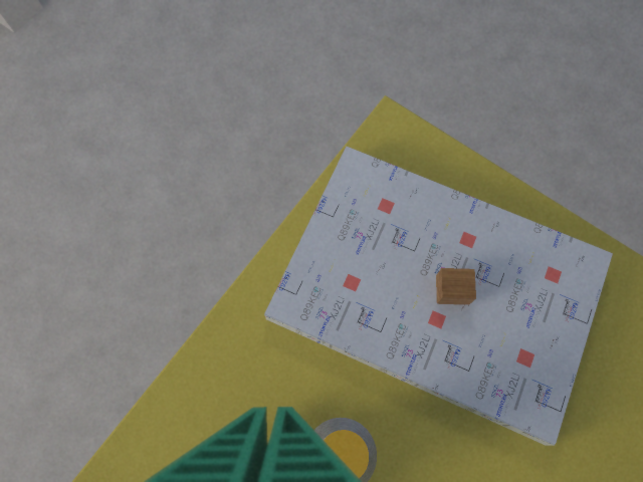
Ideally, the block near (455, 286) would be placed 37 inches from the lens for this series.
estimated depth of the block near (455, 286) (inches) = 18.2
